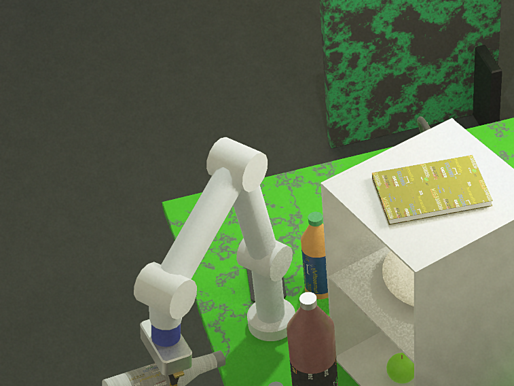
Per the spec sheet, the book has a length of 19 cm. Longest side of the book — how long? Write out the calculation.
True span = 19.0 cm (as stated)
So the length is 19.0 cm.
